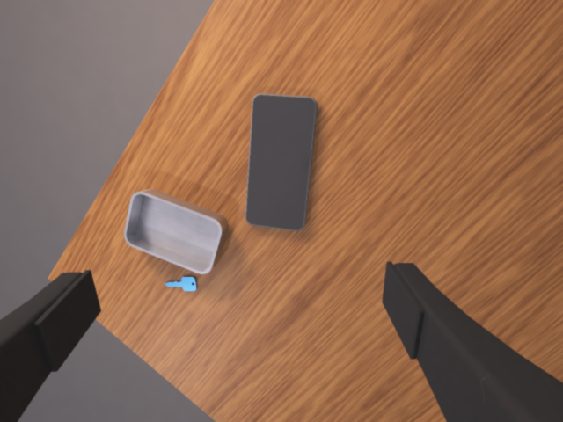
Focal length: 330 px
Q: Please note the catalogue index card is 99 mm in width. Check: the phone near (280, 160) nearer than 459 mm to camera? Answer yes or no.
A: yes
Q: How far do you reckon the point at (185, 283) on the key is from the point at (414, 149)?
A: about 318 mm
